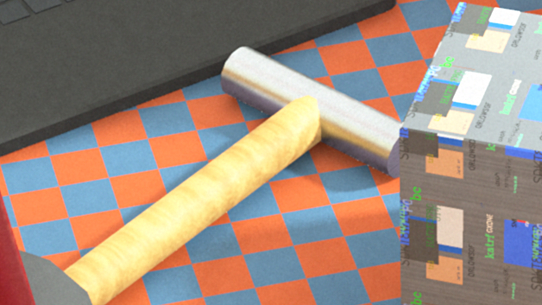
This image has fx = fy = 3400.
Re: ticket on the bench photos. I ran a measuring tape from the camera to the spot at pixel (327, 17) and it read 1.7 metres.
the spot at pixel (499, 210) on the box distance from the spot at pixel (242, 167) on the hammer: 0.2 metres
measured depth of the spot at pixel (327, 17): 1.7 metres
